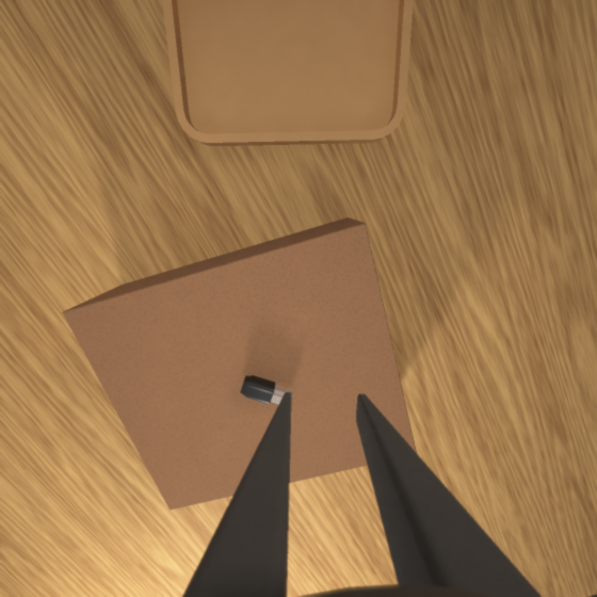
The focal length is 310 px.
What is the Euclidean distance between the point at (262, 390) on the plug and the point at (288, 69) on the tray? About 25.8 centimeters
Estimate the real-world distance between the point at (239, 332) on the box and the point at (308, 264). About 7.3 centimeters
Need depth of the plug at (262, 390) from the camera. About 23.6 centimeters
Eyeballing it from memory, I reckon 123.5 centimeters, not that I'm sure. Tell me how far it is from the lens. About 23.6 centimeters
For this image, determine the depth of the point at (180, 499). About 28.6 centimeters
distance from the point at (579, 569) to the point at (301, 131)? About 66.2 centimeters
